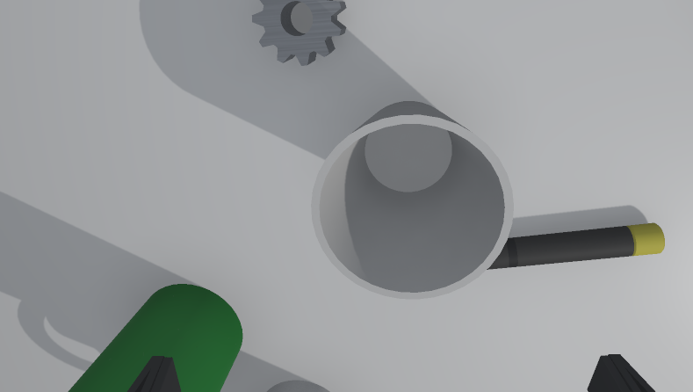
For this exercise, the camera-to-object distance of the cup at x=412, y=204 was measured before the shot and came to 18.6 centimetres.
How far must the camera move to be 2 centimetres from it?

That comes to 16.6 centimetres.

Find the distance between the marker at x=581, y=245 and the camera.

It's 18.7 centimetres away.

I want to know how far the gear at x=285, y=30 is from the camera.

Depth: 16.5 centimetres.

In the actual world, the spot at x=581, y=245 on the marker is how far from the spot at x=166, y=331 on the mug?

It comes to 16.8 centimetres.

